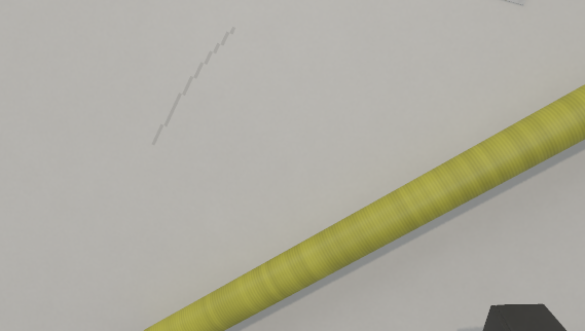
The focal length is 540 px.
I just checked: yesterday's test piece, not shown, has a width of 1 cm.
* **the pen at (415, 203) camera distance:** 10 cm.
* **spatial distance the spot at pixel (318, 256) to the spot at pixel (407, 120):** 3 cm.
